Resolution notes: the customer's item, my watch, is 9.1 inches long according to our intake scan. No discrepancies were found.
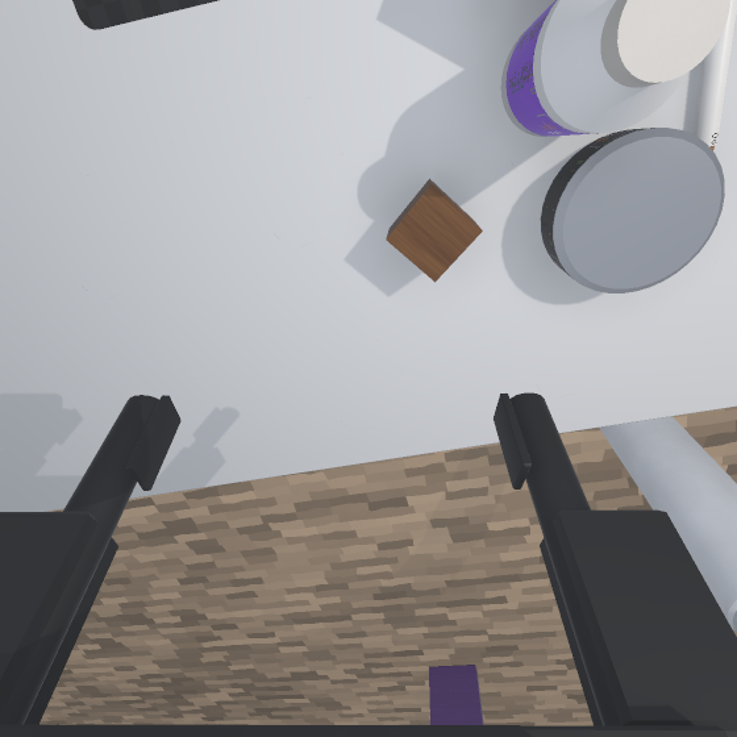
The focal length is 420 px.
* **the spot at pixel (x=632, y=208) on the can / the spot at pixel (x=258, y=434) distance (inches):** 12.1
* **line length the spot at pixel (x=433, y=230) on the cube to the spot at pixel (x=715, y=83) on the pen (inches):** 6.2
